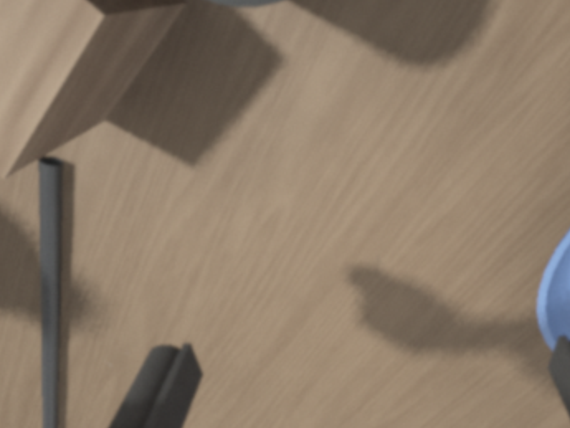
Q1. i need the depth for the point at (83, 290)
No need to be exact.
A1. 19 cm

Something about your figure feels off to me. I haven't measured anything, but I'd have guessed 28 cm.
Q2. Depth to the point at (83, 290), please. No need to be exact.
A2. 19 cm

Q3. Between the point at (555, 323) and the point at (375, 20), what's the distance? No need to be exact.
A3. 13 cm

